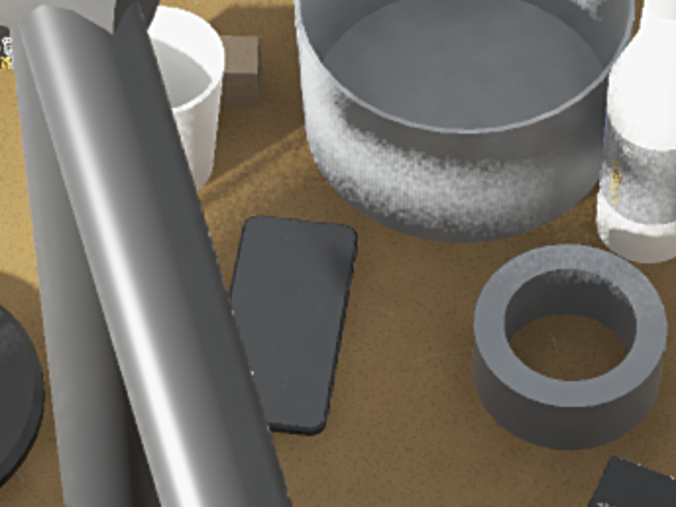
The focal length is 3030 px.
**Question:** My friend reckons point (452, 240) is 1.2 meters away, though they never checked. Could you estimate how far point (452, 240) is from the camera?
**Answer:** Approx. 1.81 meters

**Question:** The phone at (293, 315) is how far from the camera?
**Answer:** Approx. 1.78 meters

